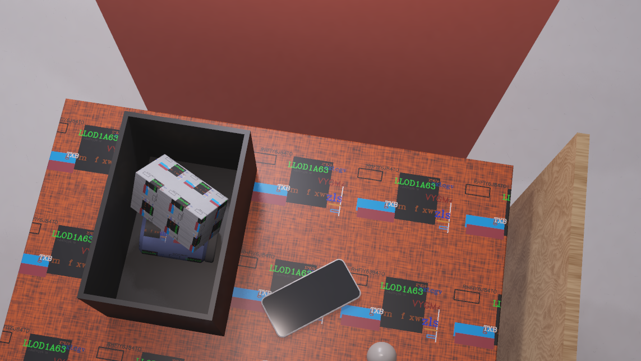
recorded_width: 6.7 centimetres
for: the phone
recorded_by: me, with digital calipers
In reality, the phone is 6.7 centimetres wide.
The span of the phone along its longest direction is 13.8 centimetres.
